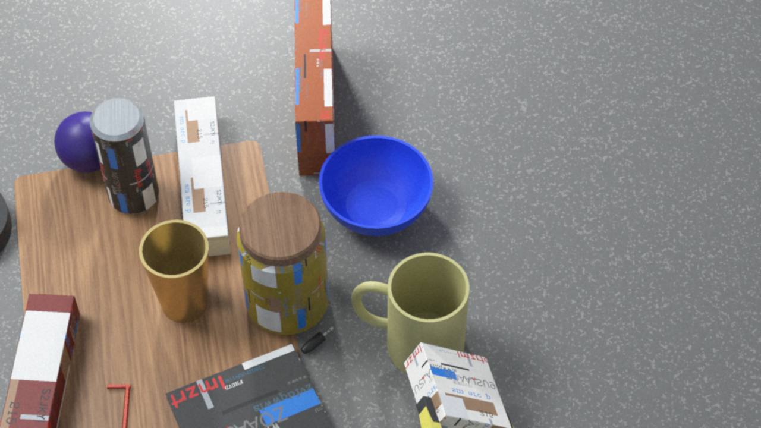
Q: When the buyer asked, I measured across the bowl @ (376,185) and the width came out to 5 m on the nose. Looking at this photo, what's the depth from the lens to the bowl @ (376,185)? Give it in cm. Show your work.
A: 5 m can't be right, so I'll go by the picture.
True span ≈ 11.6 cm
Edge pixels: (319, 185), (432, 185)
Span in the image = 432 − 319 = 113 px
Focal length ≈ 1570 px
Distance = focal length × true span / span in the image = 1570 × 11.6 / 113 = 161.2 cm
